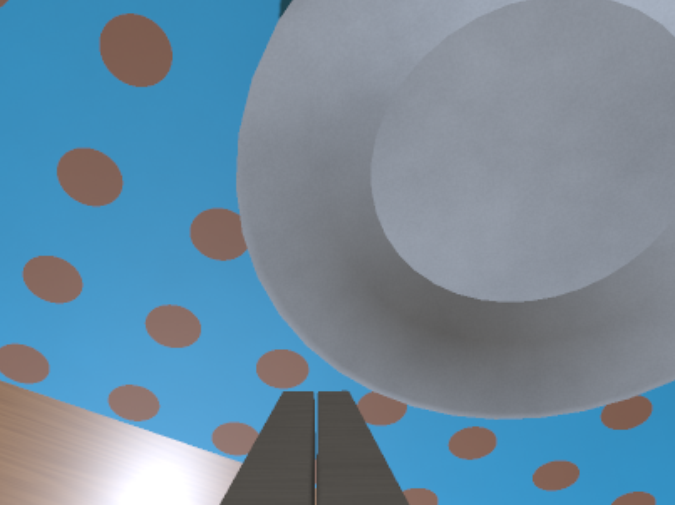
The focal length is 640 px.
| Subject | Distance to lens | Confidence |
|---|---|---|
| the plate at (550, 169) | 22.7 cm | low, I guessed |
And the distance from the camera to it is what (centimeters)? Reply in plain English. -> The distance between the lens and the plate at (550, 169) is 18.8 cm.
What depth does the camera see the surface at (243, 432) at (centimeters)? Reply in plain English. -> Measured from the camera, the surface at (243, 432) is 25.2 cm away.
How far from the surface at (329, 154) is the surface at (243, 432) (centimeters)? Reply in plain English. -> In the real scene, the surface at (243, 432) and the surface at (329, 154) are separated by 12.8 cm, point to point.
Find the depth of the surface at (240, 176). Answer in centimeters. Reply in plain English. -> Relative to the camera, the surface at (240, 176) sits at a depth of 16.9 cm.
